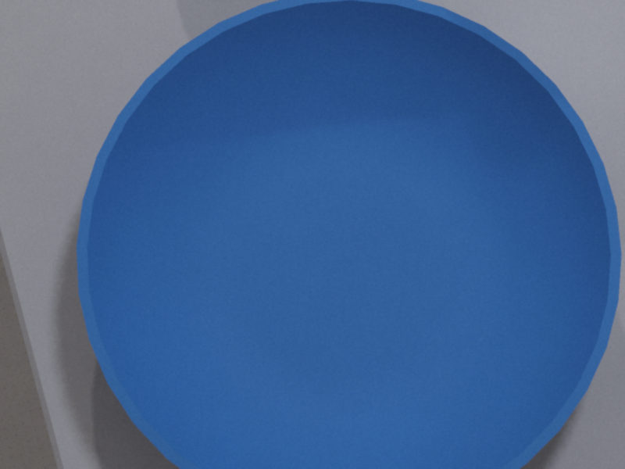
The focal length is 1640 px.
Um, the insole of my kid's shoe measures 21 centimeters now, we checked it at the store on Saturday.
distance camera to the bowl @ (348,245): 48.7 centimeters
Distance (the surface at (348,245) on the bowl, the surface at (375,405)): 4.8 centimeters
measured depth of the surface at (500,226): 48.5 centimeters
